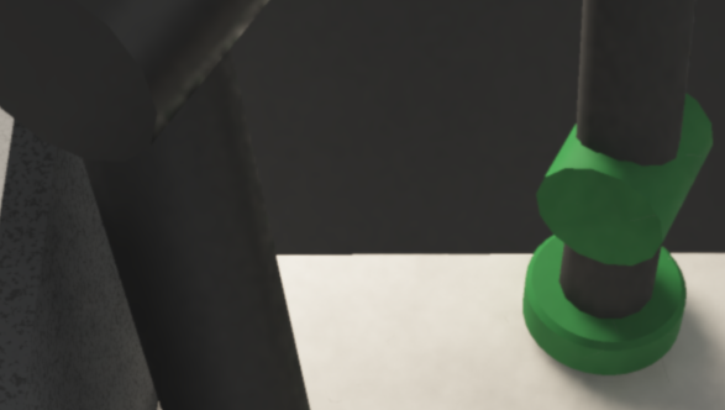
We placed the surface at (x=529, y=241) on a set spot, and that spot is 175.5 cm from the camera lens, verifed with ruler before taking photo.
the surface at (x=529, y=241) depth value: 175.5 cm
